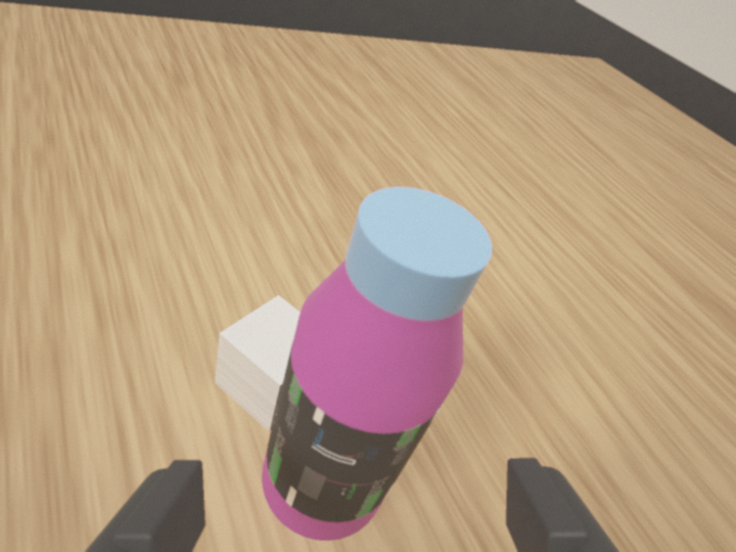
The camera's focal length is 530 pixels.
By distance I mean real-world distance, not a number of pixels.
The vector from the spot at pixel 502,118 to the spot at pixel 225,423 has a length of 38 centimeters.
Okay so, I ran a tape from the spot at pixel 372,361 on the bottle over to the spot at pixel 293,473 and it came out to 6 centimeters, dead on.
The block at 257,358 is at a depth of 19 centimeters.
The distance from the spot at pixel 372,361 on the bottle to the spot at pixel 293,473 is 6 centimeters.
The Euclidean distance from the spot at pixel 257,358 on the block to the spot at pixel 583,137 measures 44 centimeters.
